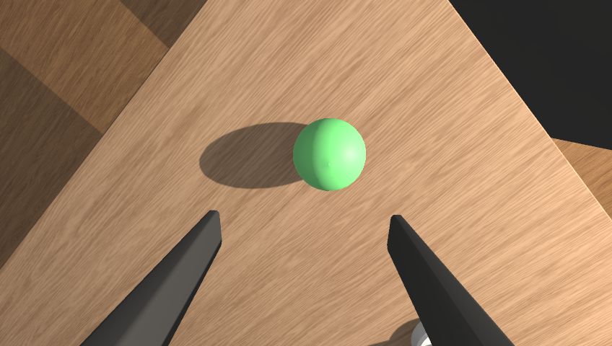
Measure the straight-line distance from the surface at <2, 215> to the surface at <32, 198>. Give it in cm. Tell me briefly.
~20.7 centimeters

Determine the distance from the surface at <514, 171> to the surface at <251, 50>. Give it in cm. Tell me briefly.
Around 29.4 centimeters, point to point.

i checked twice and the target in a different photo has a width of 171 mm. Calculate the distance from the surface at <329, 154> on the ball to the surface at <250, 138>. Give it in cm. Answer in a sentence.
My estimate is 10.4 centimeters.

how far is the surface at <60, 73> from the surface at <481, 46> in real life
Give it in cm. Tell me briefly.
Approximately 149.7 centimeters.

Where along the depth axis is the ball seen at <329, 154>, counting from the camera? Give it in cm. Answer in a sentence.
I'd estimate 21.3 centimeters.

